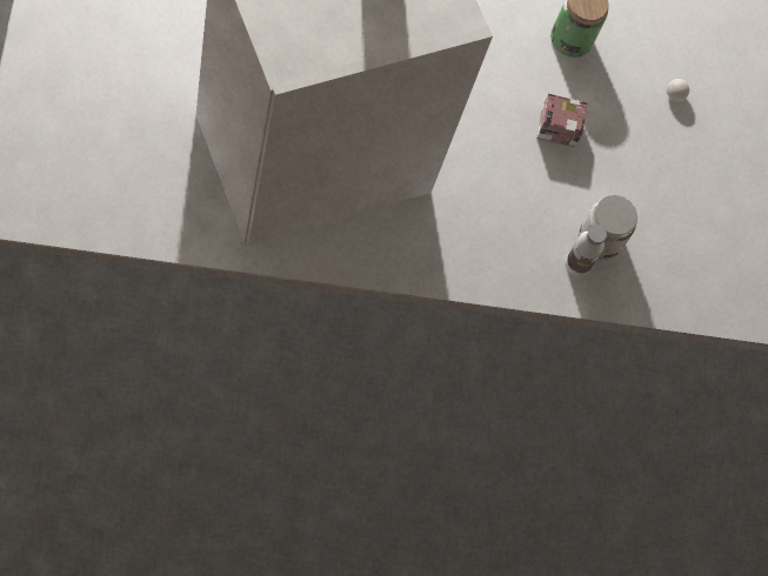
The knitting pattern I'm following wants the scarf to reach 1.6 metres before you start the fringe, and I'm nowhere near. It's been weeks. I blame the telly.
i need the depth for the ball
roughly 3.02 metres
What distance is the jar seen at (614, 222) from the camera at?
roughly 2.82 metres
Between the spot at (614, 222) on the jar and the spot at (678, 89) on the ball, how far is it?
roughly 0.33 metres
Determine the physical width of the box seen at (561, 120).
roughly 0.08 metres
